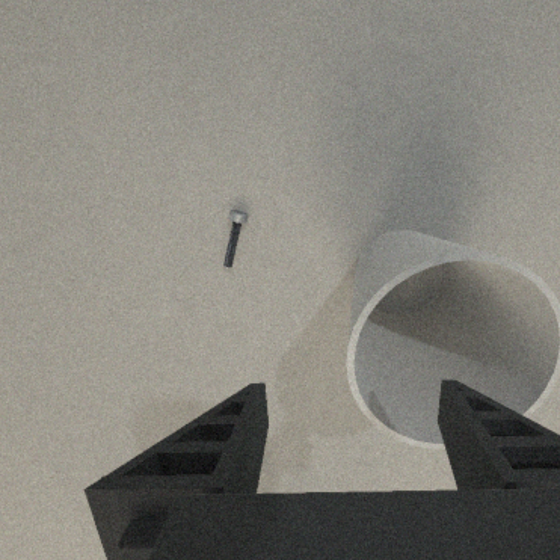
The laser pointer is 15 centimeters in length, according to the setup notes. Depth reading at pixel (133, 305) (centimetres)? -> About 27.9 centimeters.
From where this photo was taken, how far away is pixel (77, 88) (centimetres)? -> About 23.8 centimeters.
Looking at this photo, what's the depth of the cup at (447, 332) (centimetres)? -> About 21.6 centimeters.
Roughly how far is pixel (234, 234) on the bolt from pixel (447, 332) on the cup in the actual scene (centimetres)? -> About 14.6 centimeters.
